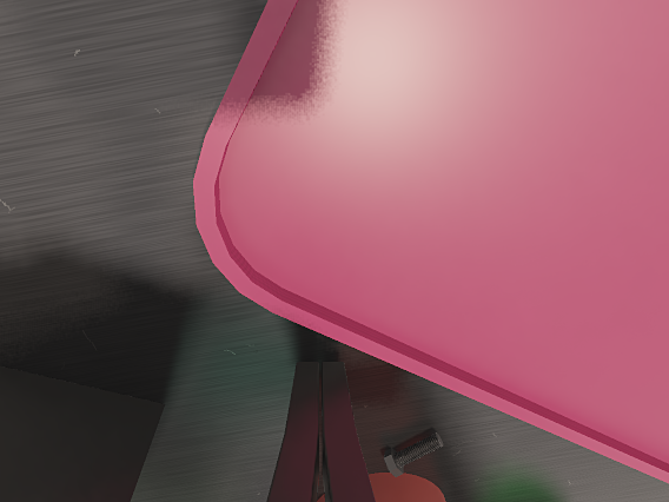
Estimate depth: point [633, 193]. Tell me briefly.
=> Approximately 0.123 m.
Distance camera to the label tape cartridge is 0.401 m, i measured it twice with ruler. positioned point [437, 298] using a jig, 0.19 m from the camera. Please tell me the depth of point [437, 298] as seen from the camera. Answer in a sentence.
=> That's 0.19 m.
